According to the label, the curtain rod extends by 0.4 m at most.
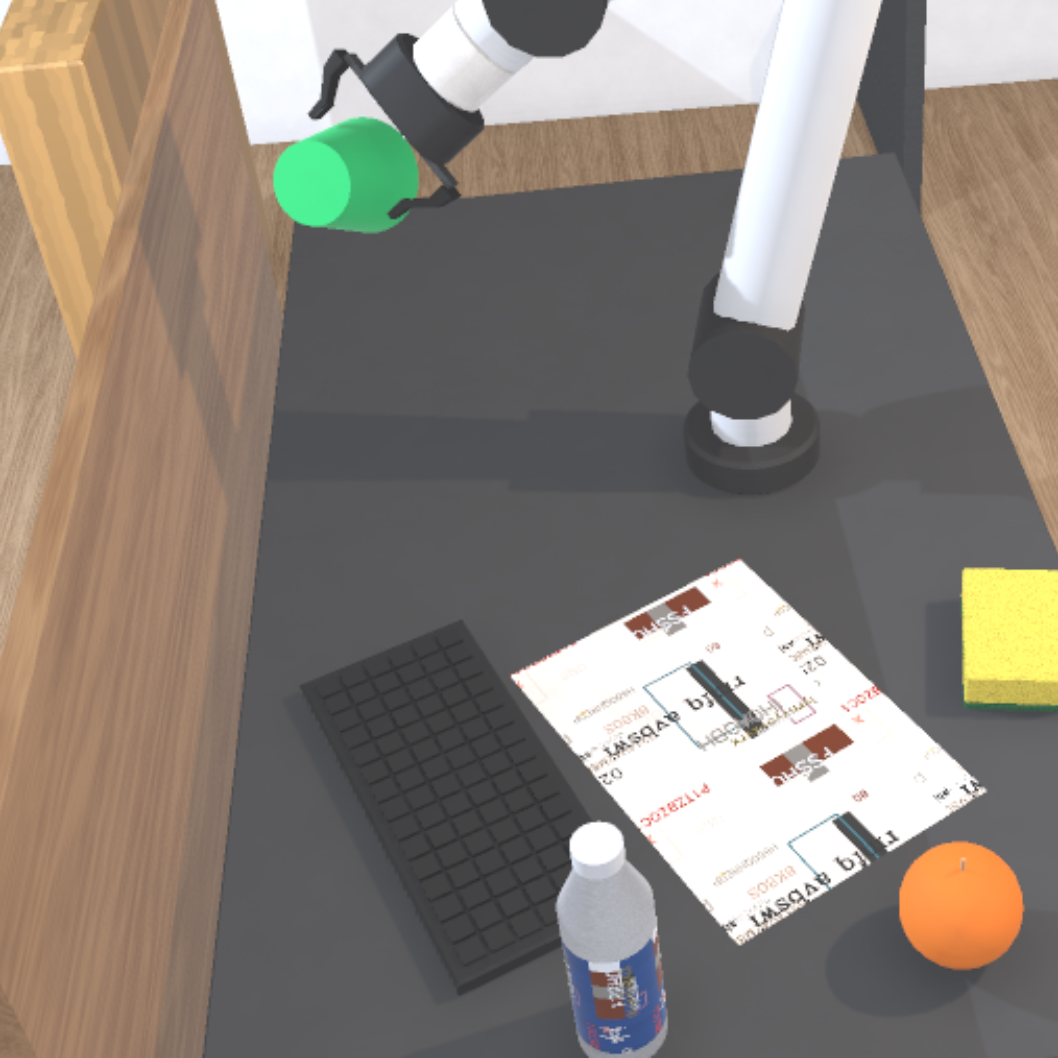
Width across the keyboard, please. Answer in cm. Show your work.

Depth ≈ 123.5 cm
Endpoints: (379, 842), (547, 755)
Apparent span = √((547 − 379)² + (842 − 755)²) = 189 px
Focal length ≈ 1800 px
Real span = depth × apparent span ÷ focal length = 123.5 × 189 ÷ 1800 = 13.0 cm
